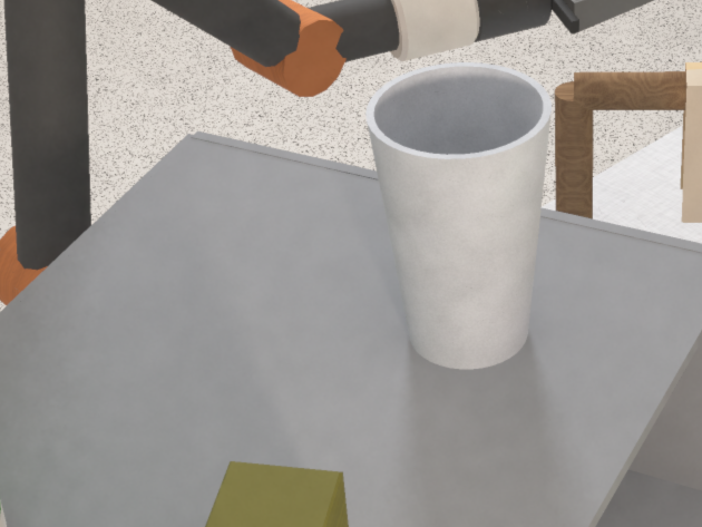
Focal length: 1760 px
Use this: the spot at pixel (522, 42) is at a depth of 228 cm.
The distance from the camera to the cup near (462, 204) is 55 cm.
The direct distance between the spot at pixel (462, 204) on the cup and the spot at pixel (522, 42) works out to 176 cm.
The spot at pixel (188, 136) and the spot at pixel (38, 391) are 17 cm apart.
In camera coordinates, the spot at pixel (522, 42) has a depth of 228 cm.
